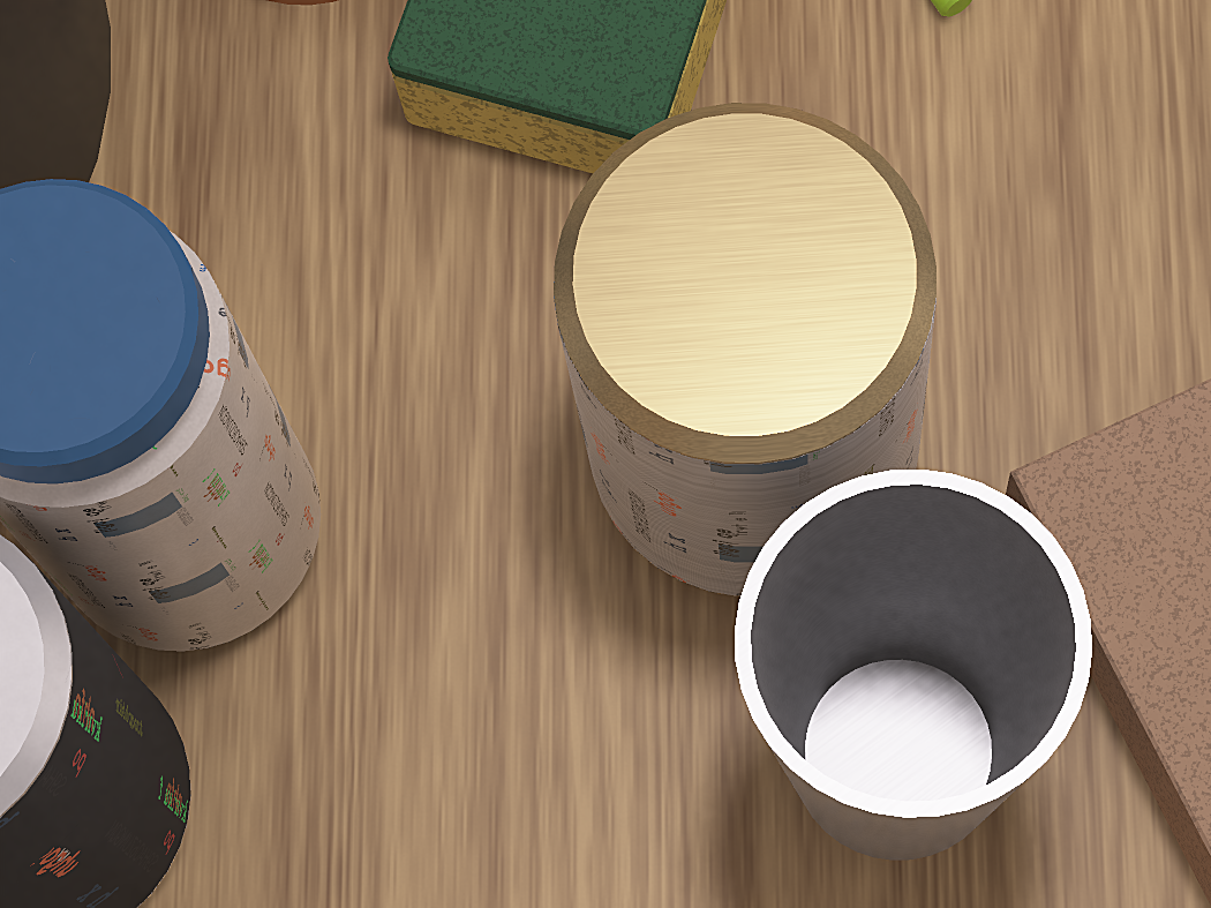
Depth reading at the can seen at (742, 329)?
59.2 centimeters from the camera.

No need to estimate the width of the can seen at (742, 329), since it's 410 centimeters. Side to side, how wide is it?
That 410 centimeters doesn't fit this picture. I'd estimate 7.1 centimeters.

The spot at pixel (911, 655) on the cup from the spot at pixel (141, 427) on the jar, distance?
About 19.3 centimeters, straight-line.

